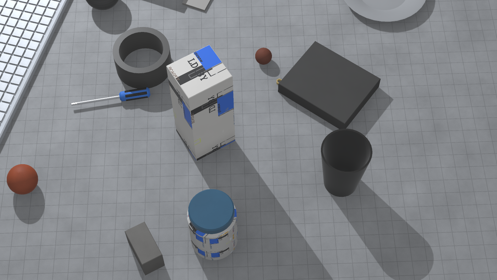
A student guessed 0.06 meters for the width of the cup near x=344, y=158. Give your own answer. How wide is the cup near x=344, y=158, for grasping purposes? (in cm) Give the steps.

Distance from the camera ~ 128.9 cm
Edge pixels: (321, 150), (364, 172)
Size in the image = sqrt((364 - 321)**2 + (172 - 150)**2) = 48 px
Focal length ~ 840 px
Real size = distance from the camera * size in the image / focal length = 128.9 * 48 / 840 = 7.4 cm
